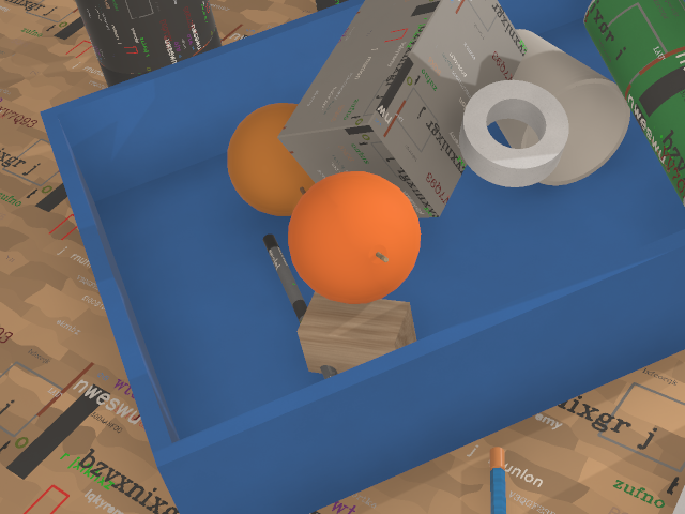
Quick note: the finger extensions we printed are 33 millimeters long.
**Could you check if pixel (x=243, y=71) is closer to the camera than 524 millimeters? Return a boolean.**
false

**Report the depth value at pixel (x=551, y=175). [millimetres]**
664

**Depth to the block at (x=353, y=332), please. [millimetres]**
566

